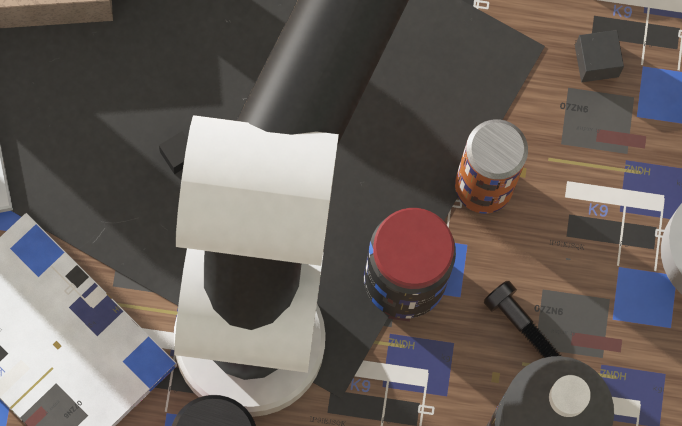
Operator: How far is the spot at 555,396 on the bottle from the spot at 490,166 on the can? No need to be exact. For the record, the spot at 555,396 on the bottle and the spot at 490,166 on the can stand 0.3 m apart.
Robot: 0.3 m.
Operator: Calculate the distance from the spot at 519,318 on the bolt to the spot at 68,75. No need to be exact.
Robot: 0.5 m.
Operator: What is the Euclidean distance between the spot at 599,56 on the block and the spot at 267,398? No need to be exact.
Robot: 0.4 m.
